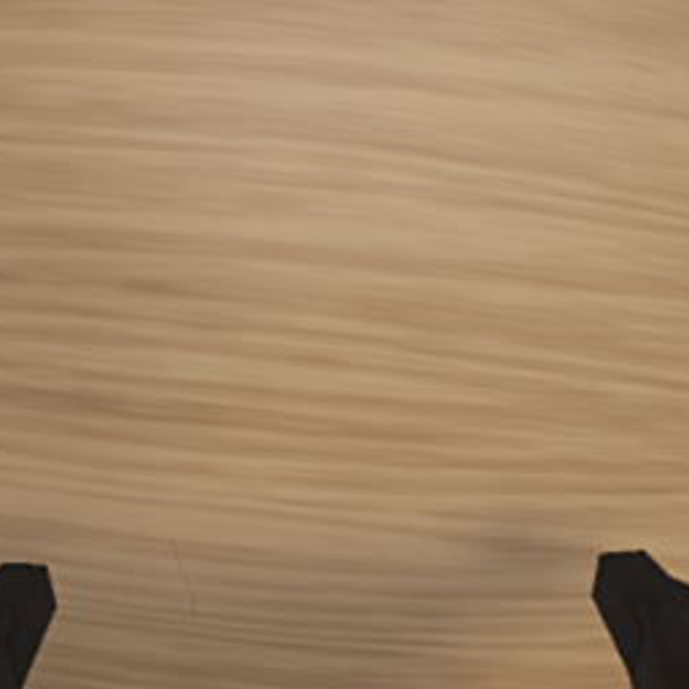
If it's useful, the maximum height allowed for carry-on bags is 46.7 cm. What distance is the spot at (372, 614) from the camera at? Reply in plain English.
The spot at (372, 614) sits about 18.7 cm away.

